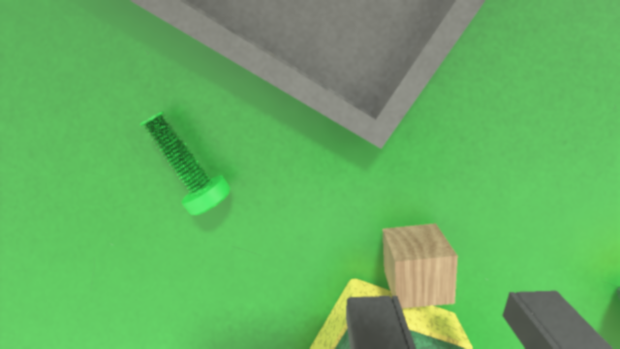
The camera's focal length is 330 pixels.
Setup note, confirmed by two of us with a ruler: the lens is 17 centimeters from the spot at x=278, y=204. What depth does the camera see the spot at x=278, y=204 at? 17 centimeters.
